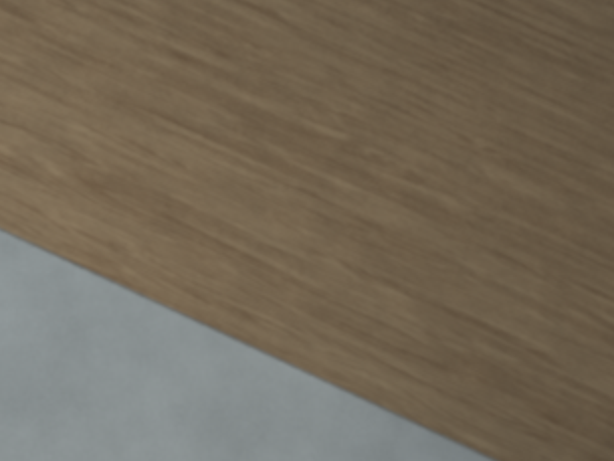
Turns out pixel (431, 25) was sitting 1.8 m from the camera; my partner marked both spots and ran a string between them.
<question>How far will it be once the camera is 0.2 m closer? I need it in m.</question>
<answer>That would be 1.6 m.</answer>
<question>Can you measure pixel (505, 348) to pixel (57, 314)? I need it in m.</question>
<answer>It comes to 1.183 m.</answer>
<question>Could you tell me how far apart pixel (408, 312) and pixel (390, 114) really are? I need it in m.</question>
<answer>It comes to 0.416 m.</answer>
